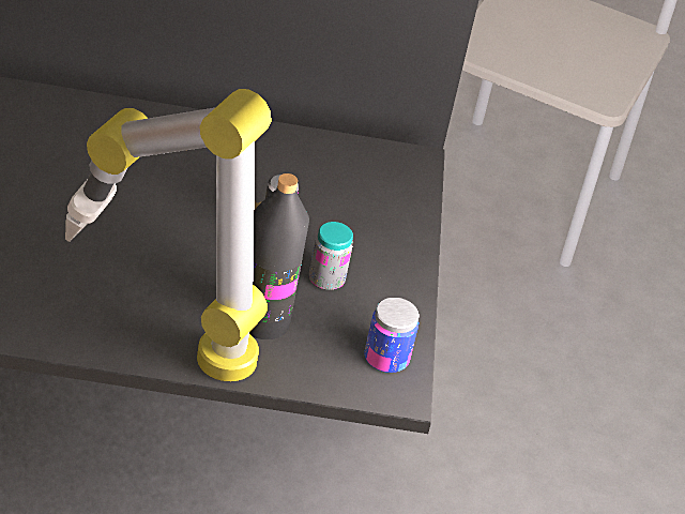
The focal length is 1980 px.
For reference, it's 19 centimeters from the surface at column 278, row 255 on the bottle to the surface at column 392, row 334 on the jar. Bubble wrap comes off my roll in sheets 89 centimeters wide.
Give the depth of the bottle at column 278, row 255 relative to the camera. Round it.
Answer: 262 centimeters
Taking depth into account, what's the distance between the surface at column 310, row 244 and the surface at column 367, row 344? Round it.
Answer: 24 centimeters
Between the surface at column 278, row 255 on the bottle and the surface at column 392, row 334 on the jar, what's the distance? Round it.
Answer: 19 centimeters
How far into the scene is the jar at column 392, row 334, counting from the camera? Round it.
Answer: 266 centimeters
